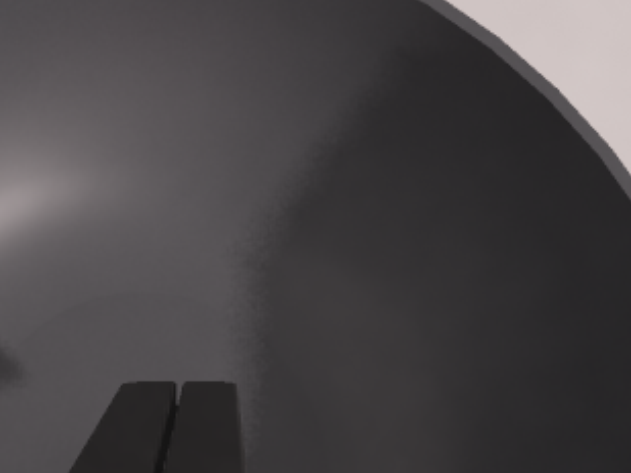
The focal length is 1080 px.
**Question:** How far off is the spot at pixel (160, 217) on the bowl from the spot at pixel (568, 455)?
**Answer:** I get 68 millimetres.

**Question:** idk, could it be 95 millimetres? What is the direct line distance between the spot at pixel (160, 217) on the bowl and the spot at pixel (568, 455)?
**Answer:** Roughly 68 millimetres in a straight line.

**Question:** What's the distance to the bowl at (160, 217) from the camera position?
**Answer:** Estimated at 164 millimetres.

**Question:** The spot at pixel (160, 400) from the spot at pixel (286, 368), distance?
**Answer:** It comes to 39 millimetres.

